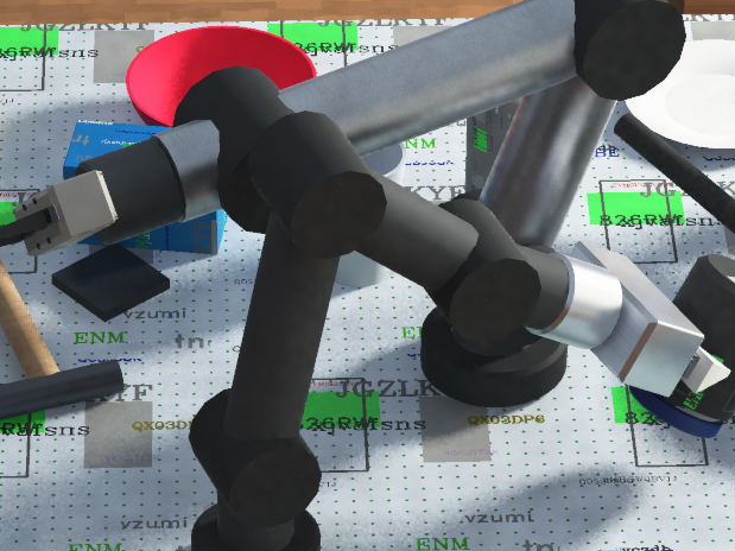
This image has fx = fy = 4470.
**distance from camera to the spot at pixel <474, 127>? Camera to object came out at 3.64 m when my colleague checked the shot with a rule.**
3.64 m

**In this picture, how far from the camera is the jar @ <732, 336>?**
about 3.37 m

